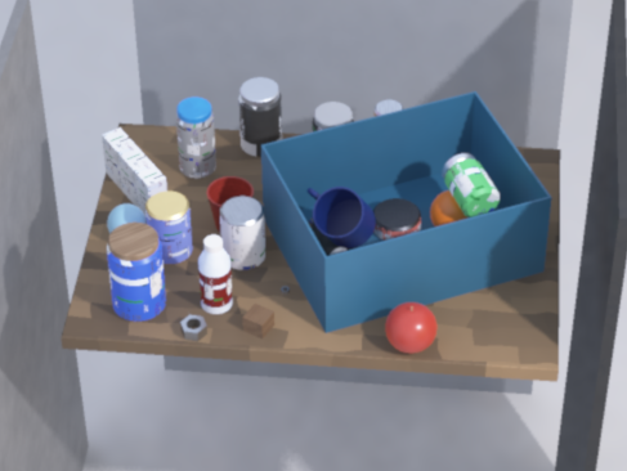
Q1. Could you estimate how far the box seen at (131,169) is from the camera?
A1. 3.34 meters

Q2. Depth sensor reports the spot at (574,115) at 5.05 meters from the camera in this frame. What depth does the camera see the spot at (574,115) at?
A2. 5.05 meters

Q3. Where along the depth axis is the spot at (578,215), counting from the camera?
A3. 4.76 meters

